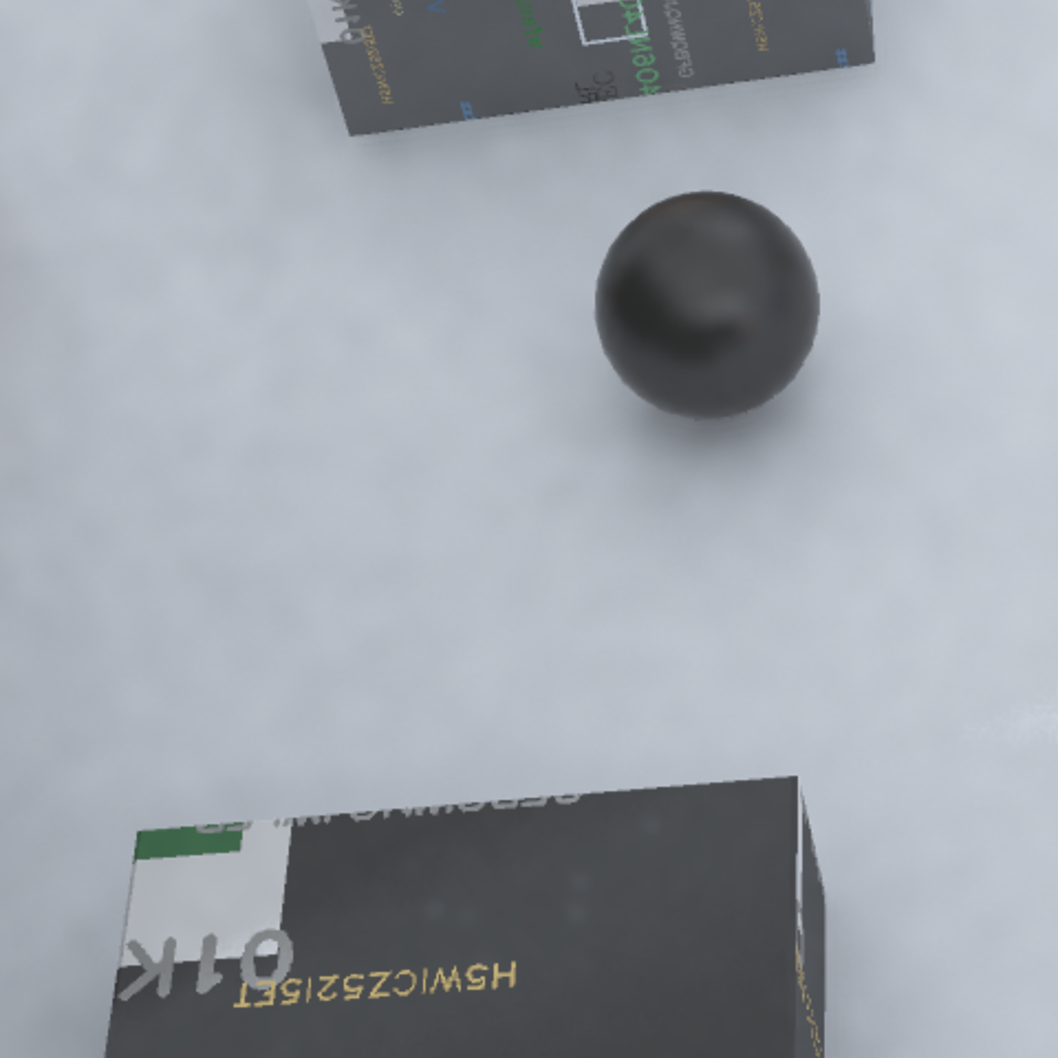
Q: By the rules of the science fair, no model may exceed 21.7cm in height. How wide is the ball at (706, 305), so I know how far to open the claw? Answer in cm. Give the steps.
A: Distance from the camera: about 51.7 cm
Edges: (596, 306), (818, 306)
Apparent size = 818 - 596 = 222 px
Focal length: about 3730 px
Real size = distance from the camera * apparent size / focal length = 51.7 * 222 / 3730 = 3.1 cm
